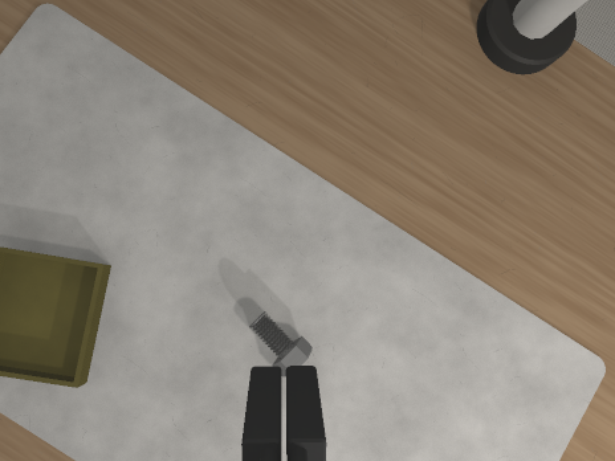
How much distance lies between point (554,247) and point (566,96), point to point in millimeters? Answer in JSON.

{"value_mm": 152}

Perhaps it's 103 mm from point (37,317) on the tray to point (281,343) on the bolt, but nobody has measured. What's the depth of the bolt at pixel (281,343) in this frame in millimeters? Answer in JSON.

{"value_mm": 370}

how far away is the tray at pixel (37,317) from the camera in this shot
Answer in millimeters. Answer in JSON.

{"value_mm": 370}

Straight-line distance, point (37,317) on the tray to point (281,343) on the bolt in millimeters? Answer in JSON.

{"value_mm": 212}

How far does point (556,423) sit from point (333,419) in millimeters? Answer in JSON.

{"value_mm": 206}

